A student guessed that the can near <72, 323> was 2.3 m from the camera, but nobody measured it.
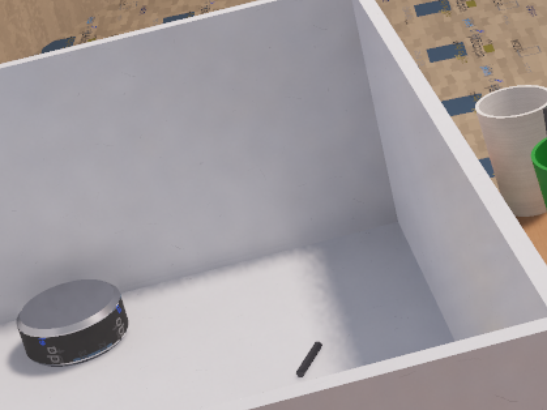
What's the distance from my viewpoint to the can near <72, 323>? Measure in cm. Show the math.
True size ≈ 8.2 cm
Edges: (23, 339), (123, 306)
Size in the image = √((123 - 23)² + (339 - 306)²) = 105 px
Focal length ≈ 1550 px
Depth = focal length · true size / size in the image = 1550 · 8.2 / 105 = 121.0 cm
